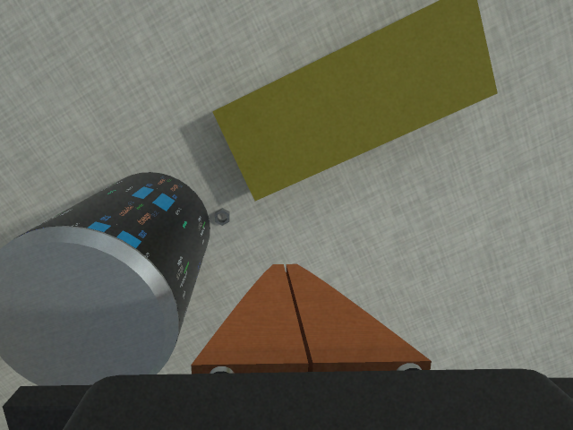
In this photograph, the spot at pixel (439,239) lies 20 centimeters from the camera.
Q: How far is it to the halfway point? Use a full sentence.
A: It works out to 10 centimeters.
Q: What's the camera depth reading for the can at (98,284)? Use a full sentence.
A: In camera coordinates, the can at (98,284) has a depth of 9 centimeters.
